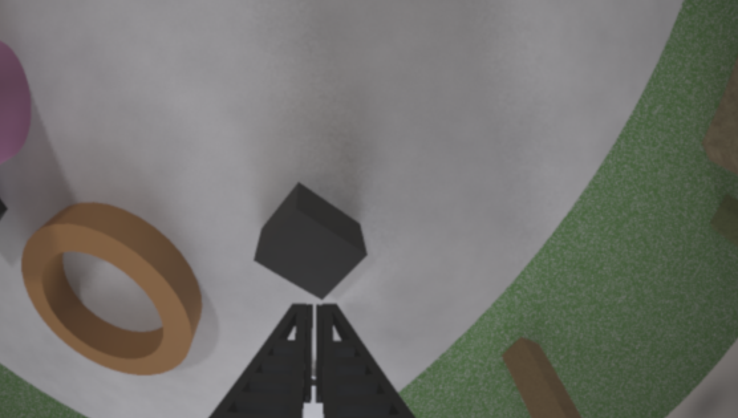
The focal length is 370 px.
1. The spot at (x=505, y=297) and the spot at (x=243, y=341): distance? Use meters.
About 1.145m, straight-line.
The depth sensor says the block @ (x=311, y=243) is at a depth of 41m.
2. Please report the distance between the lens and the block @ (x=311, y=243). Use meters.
41m can't be right. It looks like about 0.145m.
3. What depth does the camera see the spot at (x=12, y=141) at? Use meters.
About 0.116m from the camera.
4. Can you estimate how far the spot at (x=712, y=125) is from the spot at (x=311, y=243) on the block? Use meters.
About 1.701m.
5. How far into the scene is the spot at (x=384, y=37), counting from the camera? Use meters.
It's 0.138m away.
